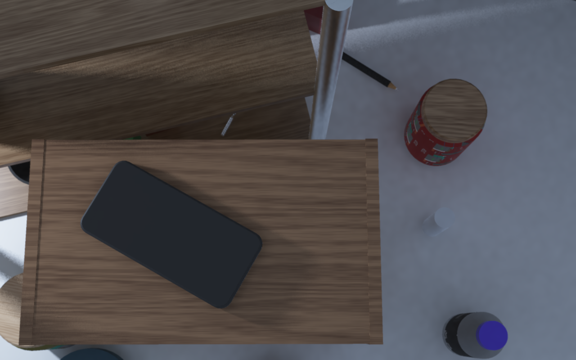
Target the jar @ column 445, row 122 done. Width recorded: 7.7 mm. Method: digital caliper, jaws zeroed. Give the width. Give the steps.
7.7 mm can't be right, so I'll go by the picture.
Distance ≈ 85.7 cm
Opposite edges: (421, 98), (468, 145)
Size in pixels = √((468 − 421)² + (145 − 98)²) = 66 px
Focal length ≈ 760 px
Real size = distance × size in pixels / focal length = 85.7 × 66 / 760 = 7.4 cm
